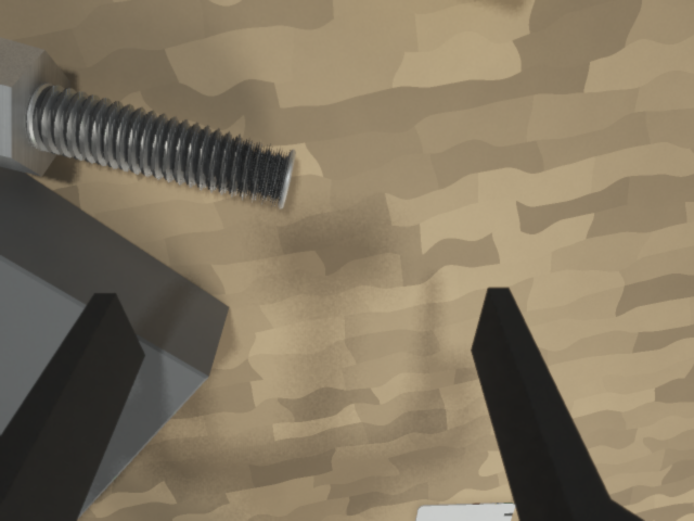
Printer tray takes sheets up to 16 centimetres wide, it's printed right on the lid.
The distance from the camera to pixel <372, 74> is 15 centimetres.
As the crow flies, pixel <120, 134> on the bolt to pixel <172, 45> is 3 centimetres.
